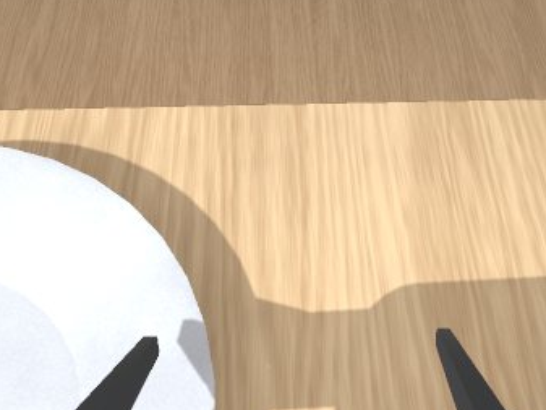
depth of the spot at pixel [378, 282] Around 16.1 cm.
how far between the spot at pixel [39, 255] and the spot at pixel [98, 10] Around 118.4 cm.
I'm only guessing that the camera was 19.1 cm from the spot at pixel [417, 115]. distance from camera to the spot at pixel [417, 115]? Around 19.4 cm.
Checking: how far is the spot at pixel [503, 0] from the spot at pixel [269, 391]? Around 130.2 cm.
